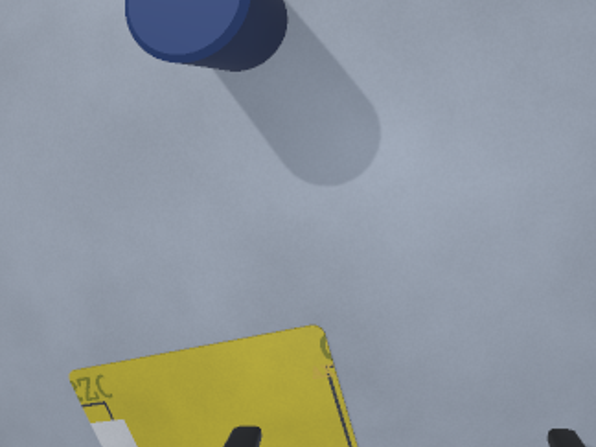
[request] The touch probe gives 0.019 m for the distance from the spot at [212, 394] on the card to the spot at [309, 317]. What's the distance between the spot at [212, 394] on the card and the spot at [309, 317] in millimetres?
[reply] 19 mm
